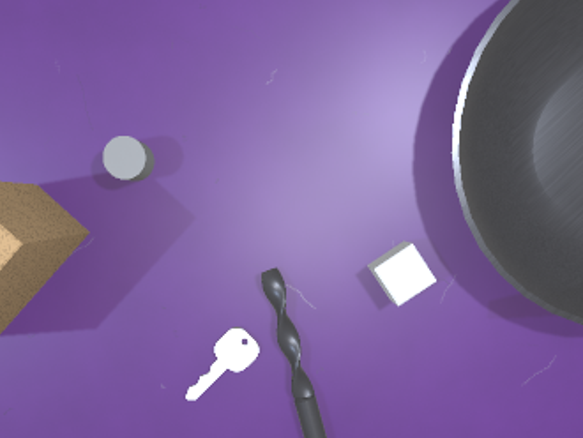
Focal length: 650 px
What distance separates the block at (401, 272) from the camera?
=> 325 mm
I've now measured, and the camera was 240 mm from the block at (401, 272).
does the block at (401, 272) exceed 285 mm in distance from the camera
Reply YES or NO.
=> NO
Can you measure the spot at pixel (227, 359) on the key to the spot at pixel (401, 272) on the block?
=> 76 mm
